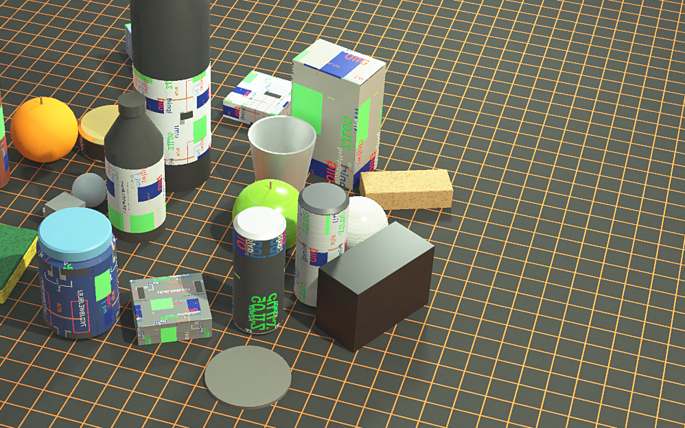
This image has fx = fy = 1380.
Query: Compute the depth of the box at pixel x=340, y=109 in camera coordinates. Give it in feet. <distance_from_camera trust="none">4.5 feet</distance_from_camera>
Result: Approximately 5.2 feet.
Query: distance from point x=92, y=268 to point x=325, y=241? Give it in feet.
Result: Estimated: 0.8 feet.
